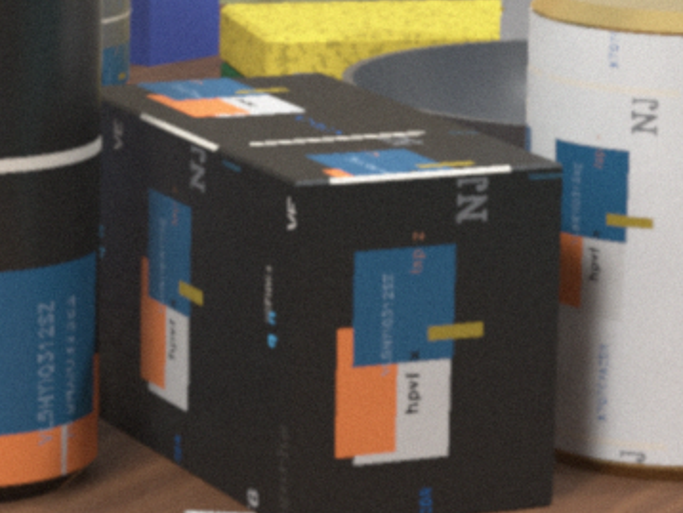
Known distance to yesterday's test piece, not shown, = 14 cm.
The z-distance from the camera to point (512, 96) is 134 cm.
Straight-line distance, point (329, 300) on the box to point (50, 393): 7 cm.
